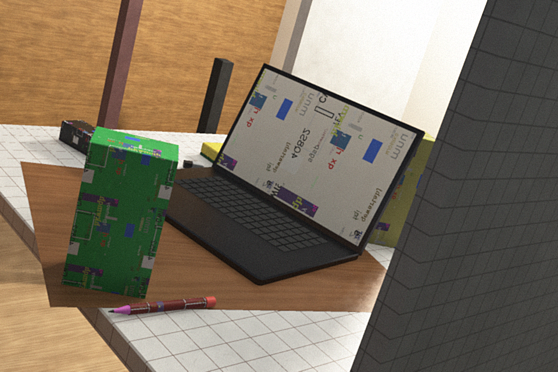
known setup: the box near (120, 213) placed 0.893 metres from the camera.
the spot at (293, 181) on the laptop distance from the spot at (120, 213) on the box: 0.571 metres
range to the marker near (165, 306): 0.921 metres
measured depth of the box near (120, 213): 0.893 metres
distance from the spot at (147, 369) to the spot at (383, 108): 2.96 metres
